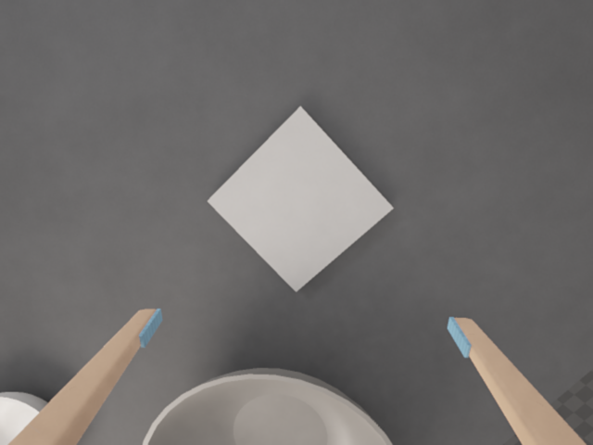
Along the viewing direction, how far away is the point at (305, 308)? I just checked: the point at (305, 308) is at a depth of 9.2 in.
9.2 in
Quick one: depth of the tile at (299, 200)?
~8.3 in
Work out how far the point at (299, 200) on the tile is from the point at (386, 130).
~2.7 in
